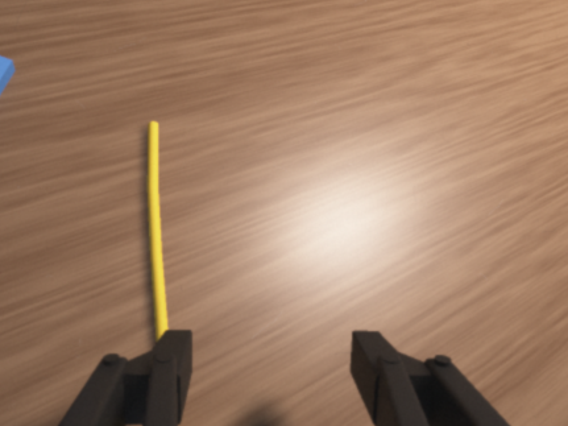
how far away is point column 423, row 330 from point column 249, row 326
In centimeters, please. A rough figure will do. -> 8
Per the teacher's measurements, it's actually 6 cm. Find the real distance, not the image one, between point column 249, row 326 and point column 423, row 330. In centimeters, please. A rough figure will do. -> 6
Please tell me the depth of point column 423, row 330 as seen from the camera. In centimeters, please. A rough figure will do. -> 15
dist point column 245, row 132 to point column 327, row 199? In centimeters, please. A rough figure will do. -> 4
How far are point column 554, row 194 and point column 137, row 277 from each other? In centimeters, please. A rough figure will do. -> 18
